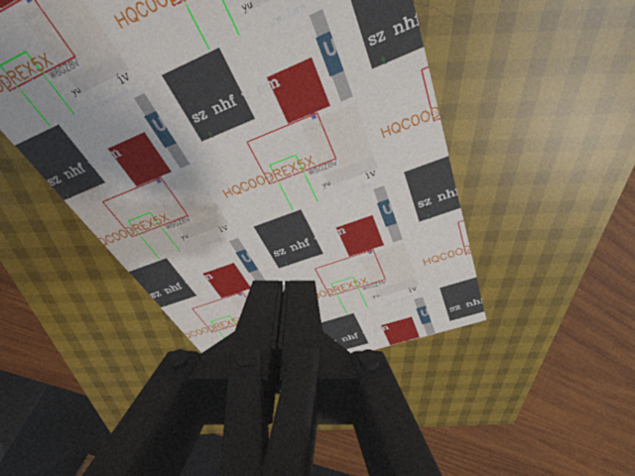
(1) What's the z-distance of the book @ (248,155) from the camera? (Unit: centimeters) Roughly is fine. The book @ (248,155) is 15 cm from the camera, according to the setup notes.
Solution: 15
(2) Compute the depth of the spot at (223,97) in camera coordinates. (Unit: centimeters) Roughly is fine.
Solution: 14
